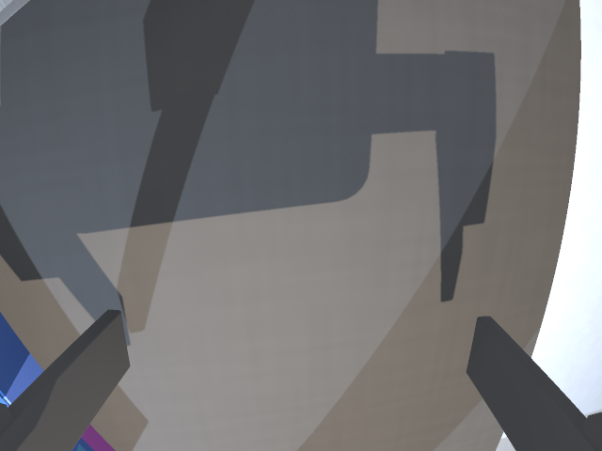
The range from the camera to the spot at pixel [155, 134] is 10.1 centimetres.
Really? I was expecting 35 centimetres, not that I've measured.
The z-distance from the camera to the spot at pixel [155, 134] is 10.1 centimetres.
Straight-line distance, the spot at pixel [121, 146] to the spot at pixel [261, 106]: 3.9 centimetres.
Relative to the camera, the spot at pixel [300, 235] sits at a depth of 11.8 centimetres.
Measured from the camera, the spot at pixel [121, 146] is 10 centimetres away.
